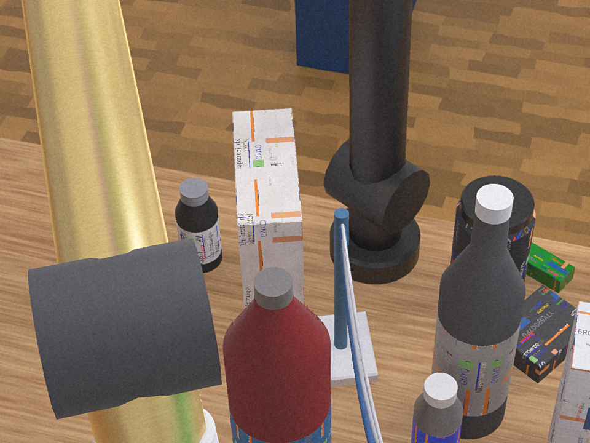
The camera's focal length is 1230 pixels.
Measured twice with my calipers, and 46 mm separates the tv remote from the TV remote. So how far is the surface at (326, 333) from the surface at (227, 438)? 265 mm
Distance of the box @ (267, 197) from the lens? 1161 mm
